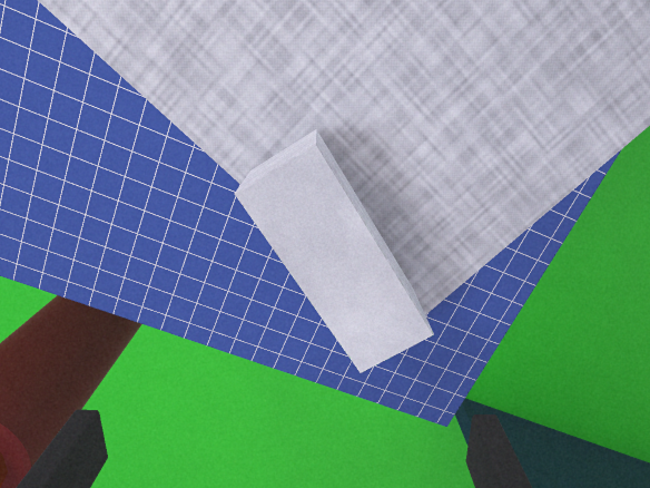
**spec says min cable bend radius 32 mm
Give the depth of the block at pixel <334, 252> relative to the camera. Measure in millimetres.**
222

